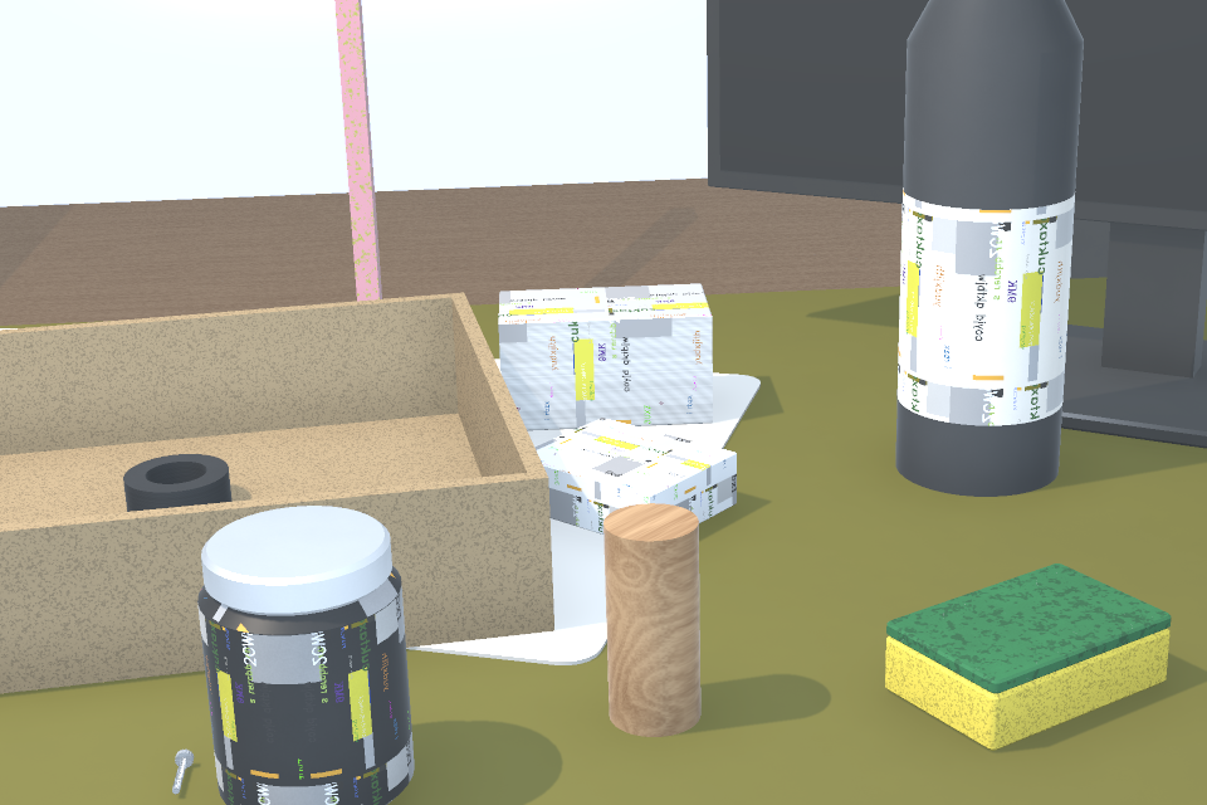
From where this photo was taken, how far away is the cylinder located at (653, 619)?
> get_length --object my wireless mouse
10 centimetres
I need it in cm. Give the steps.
True span ≈ 9.4 cm
Endpoints: (650, 503), (654, 736)
Span in the image = √((654 − 650)² + (736 − 503)²) = 233 px
Focal length ≈ 1870 px
Distance = focal length × true span ÷ span in the image = 1870 × 9.4 ÷ 233 = 75.4 cm
